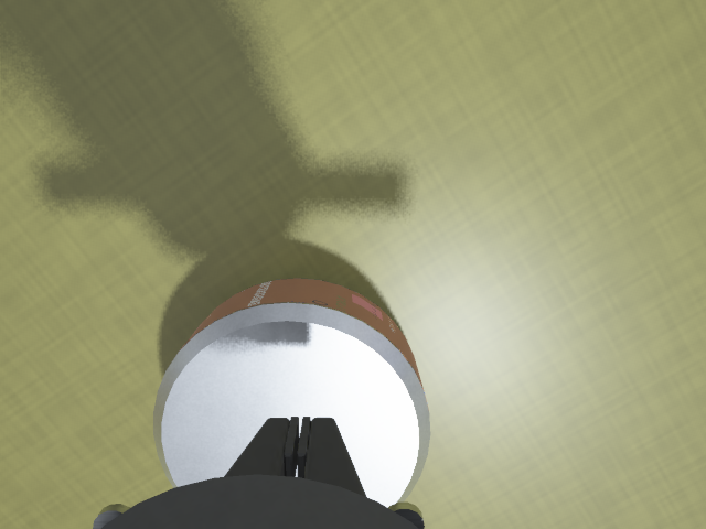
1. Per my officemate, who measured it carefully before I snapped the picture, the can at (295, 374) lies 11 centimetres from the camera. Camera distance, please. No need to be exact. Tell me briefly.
Based on your figure, 11 centimetres.
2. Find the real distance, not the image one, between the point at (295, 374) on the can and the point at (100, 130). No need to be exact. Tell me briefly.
Straight line: 8 centimetres.
